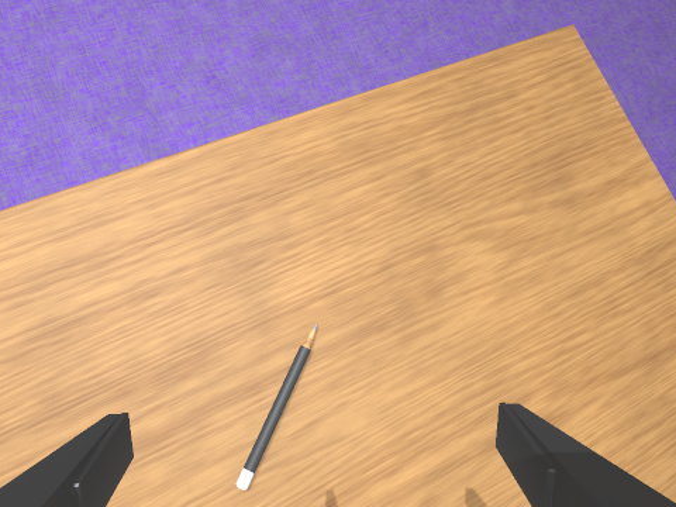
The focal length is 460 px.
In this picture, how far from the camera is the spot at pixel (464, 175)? 401 mm
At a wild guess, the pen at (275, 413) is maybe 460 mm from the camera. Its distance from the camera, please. 315 mm
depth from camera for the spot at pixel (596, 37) 1593 mm
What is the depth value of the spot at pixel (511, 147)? 418 mm
